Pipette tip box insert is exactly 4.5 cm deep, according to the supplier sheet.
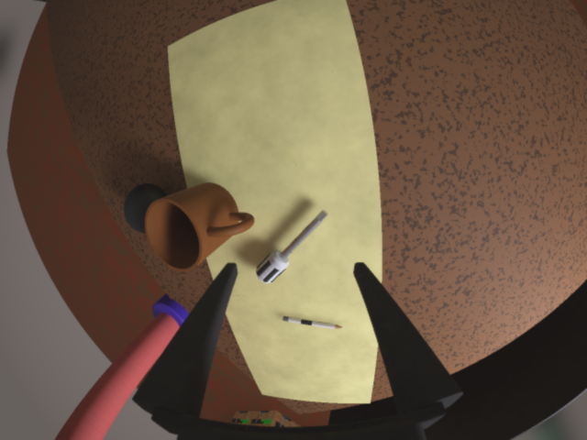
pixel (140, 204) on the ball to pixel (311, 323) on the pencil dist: 26.6 cm
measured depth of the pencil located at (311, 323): 29.5 cm
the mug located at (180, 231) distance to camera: 26.7 cm
